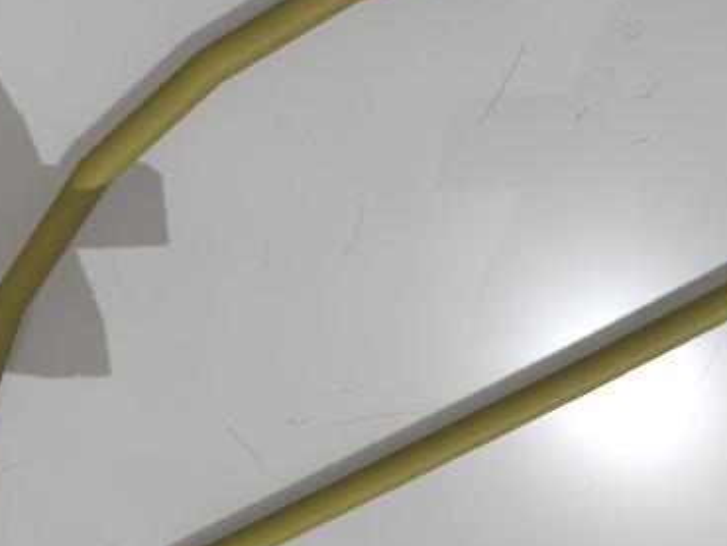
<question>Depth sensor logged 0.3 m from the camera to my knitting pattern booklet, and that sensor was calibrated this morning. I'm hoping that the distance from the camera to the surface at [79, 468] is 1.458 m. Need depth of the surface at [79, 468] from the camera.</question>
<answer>about 0.179 m</answer>
